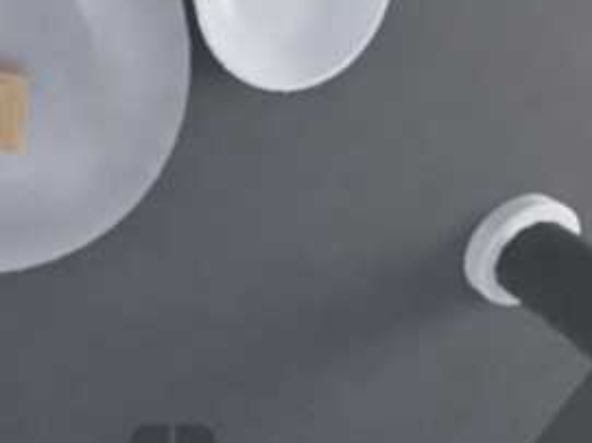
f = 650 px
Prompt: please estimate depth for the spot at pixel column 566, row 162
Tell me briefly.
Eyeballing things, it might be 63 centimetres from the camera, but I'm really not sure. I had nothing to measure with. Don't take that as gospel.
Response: Depth: 54.5 centimetres.

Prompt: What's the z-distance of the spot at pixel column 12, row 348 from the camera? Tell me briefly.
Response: Its depth is about 41.8 centimetres.

